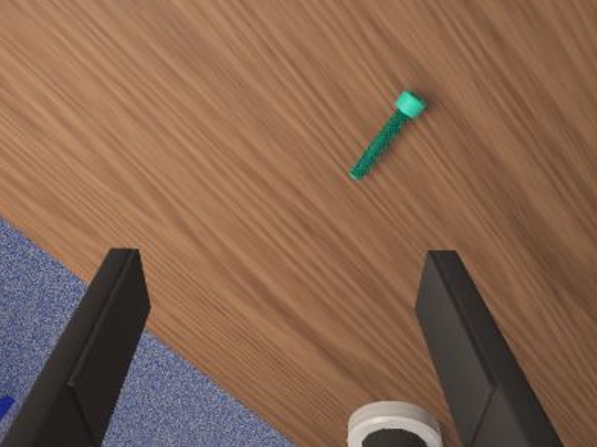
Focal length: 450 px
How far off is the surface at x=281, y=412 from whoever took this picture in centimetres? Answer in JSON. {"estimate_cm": 45.9}
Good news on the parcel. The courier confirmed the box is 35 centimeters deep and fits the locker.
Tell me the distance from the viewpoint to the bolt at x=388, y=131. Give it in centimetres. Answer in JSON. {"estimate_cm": 28}
